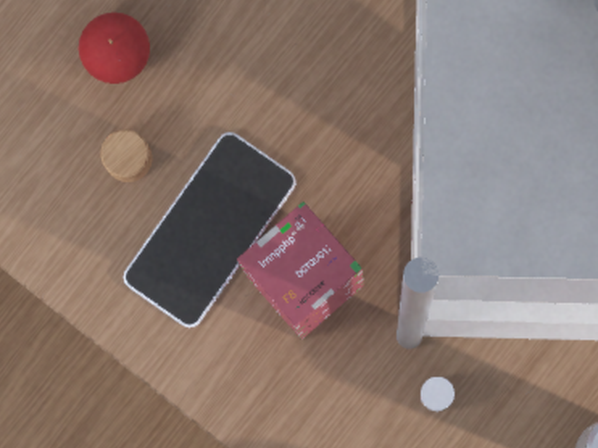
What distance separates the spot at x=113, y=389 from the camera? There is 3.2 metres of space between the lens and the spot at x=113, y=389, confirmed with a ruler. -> 3.2 metres
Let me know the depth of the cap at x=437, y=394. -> 2.4 metres
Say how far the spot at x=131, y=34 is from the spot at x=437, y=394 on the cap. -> 0.4 metres
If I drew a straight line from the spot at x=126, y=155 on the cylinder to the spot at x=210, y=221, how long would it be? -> 0.1 metres
